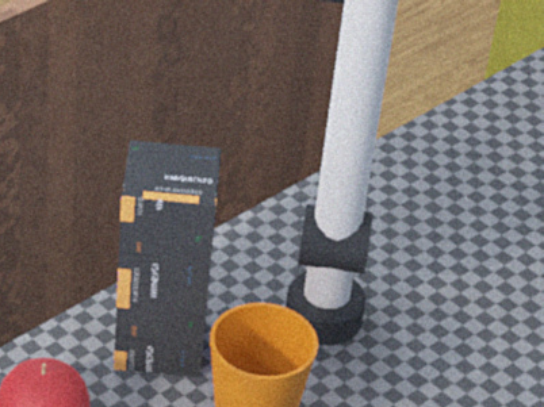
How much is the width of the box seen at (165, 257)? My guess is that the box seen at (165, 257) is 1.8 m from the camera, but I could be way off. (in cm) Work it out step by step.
Distance from the camera ≈ 154.7 cm
Edges: (119, 254), (210, 263)
Size in the image = √((210 - 119)² + (263 - 254)²) = 91 px
Focal length ≈ 1920 px
Real size = distance from the camera × size in the image / focal length = 154.7 × 91 / 1920 = 7.3 cm
